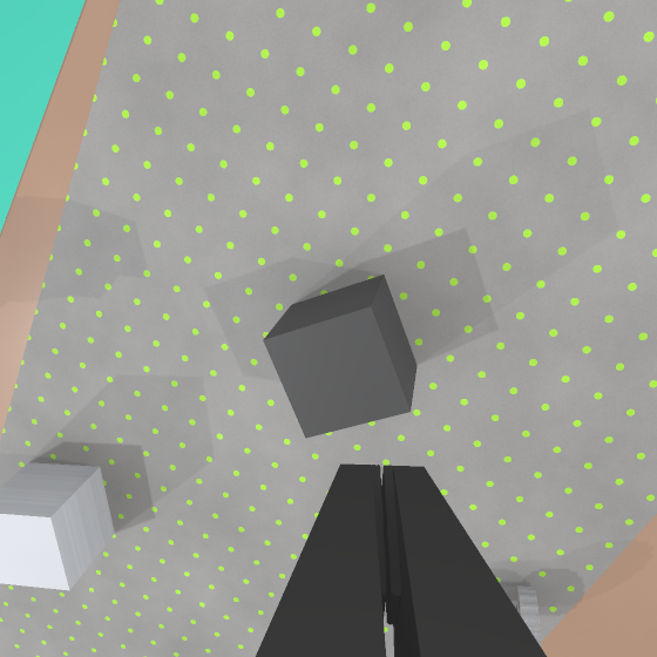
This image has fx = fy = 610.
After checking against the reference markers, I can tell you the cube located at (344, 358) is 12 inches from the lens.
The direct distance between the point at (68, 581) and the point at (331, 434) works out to 7.8 inches.
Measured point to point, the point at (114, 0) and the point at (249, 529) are 13.3 inches apart.
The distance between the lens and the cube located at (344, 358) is 12 inches.
